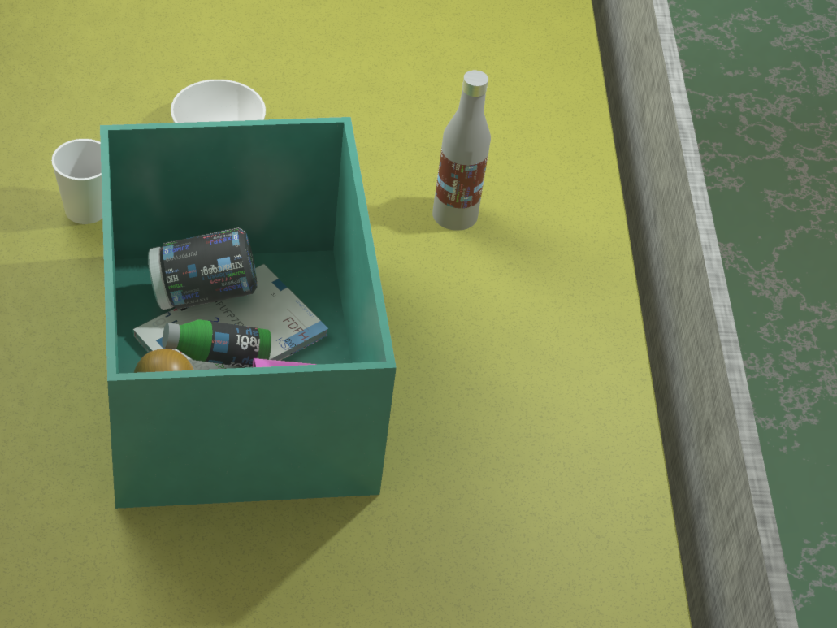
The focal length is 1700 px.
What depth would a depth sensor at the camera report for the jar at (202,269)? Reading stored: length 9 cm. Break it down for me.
Real size = 9.0 cm, as given
Endpoints: (151, 280), (252, 259)
Size in the image = √((252 − 151)² + (280 − 259)²) = 103 px
Distance from the camera = focal length × real size / size in the image = 1700 × 9.0 / 103 = 148.5 cm
